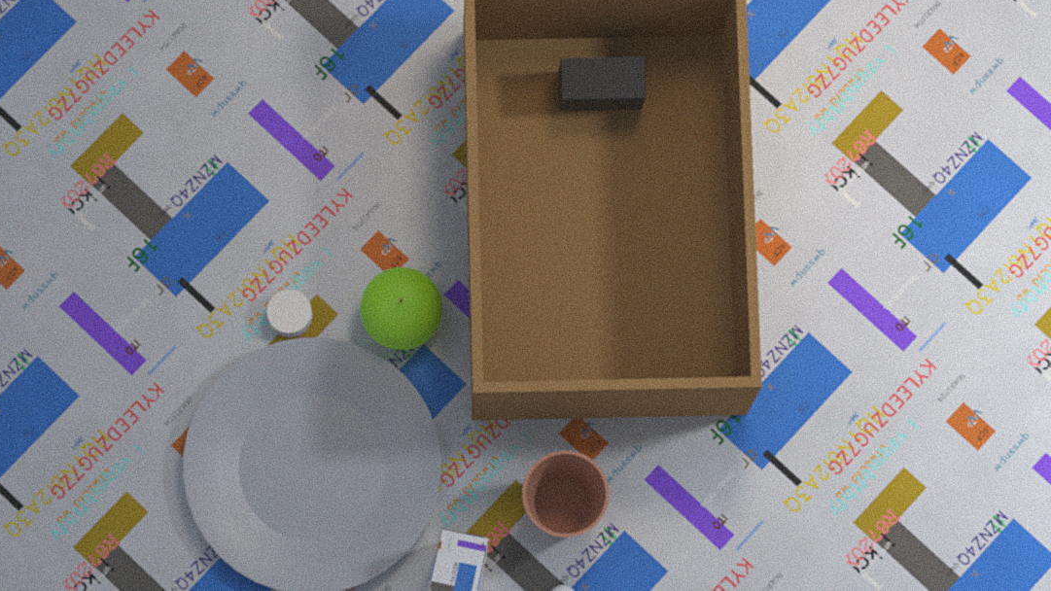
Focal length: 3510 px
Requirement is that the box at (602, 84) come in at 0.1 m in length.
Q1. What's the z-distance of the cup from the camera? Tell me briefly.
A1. Somewhere near 3.31 m.

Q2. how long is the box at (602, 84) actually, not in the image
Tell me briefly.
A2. That's around 0.08 m.

